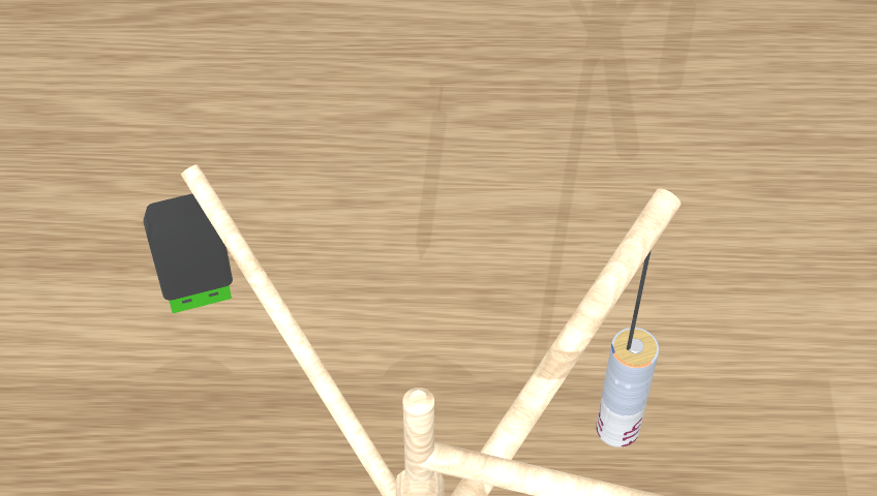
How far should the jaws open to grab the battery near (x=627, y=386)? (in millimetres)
About 17 mm.
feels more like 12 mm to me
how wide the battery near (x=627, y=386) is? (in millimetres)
About 17 mm.
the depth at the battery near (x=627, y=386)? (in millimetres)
About 573 mm.
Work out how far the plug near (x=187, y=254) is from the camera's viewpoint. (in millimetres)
About 467 mm.
